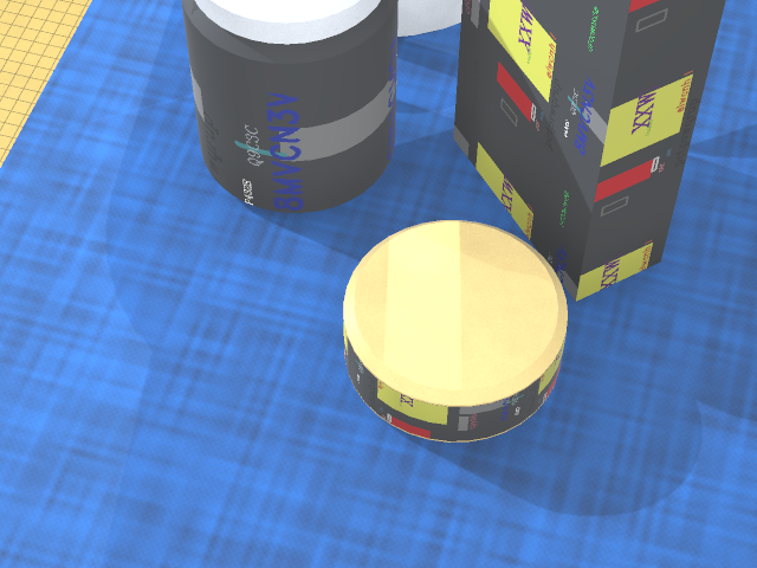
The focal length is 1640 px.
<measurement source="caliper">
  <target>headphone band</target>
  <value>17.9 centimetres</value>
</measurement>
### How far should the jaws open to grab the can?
8.3 centimetres, roughly.

